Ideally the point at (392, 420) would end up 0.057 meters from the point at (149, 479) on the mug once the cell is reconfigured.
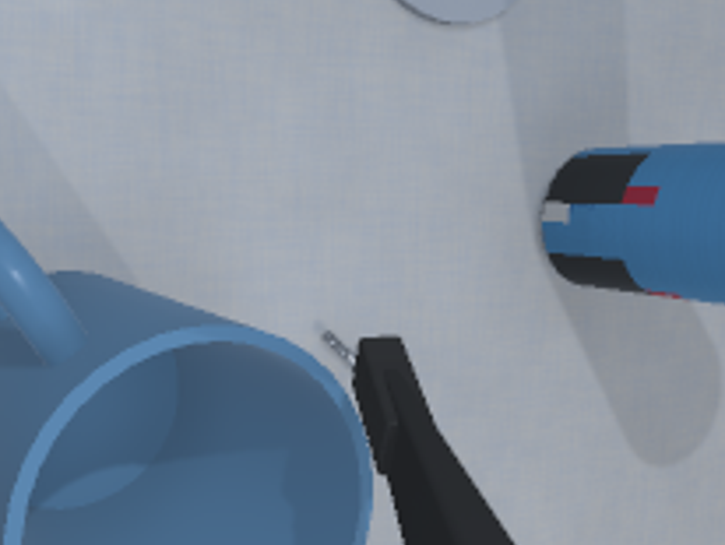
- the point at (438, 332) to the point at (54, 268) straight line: 0.144 meters
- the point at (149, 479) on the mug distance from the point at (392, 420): 0.122 meters
